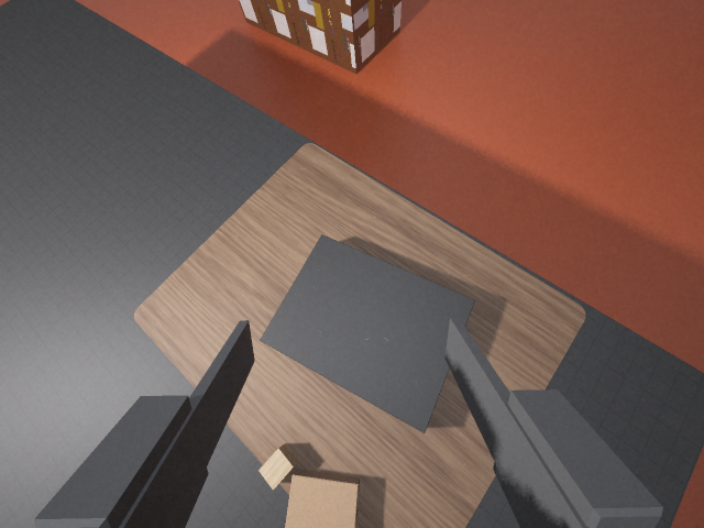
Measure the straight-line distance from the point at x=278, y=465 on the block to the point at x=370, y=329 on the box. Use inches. 7.5in
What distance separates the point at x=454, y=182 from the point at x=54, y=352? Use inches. 49.9in
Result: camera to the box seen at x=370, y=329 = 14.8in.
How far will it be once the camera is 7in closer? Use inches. 7.8in
